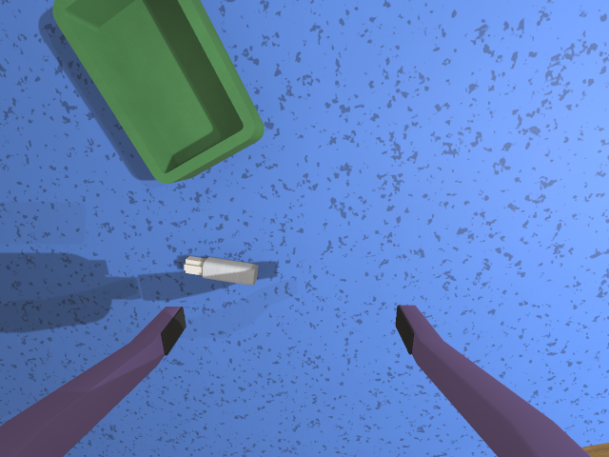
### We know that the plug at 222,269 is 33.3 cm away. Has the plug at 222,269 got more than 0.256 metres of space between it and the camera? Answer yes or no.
Yes.

